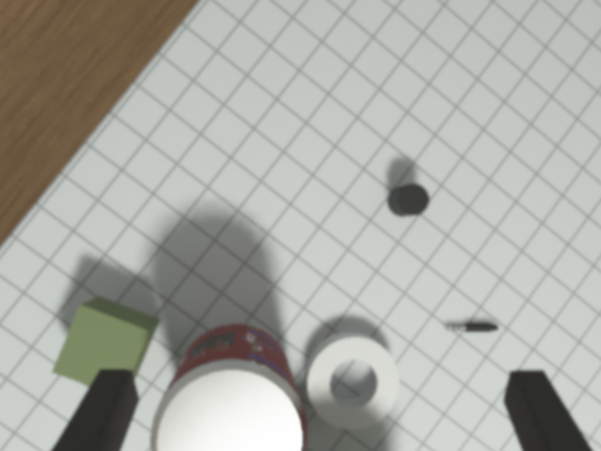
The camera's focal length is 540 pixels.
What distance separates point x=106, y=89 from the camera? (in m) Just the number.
1.216
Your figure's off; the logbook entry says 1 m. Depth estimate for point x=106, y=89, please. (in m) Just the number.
1
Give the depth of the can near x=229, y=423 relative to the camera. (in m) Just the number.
0.205
